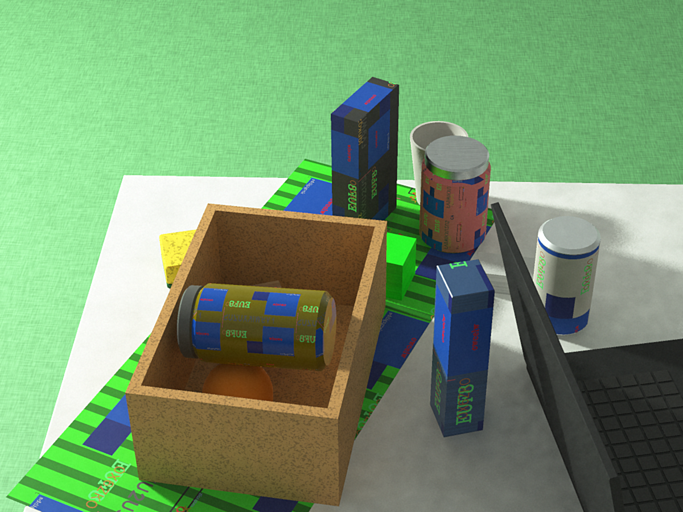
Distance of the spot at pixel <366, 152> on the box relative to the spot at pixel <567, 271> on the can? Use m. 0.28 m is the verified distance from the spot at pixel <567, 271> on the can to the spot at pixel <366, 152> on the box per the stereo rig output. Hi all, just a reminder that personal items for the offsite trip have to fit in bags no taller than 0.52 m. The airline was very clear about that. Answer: 0.28 m.
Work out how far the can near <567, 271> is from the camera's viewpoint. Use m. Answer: 1.38 m.
